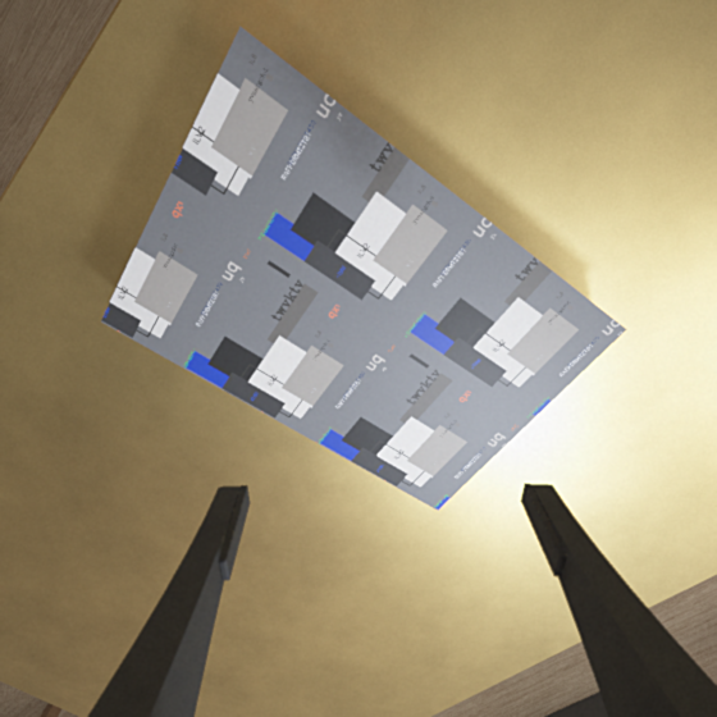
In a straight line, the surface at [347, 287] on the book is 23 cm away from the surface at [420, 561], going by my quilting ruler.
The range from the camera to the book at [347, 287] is 21.5 cm.
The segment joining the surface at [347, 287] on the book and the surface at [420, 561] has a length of 23 cm.
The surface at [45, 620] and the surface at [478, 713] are 215.8 cm apart.
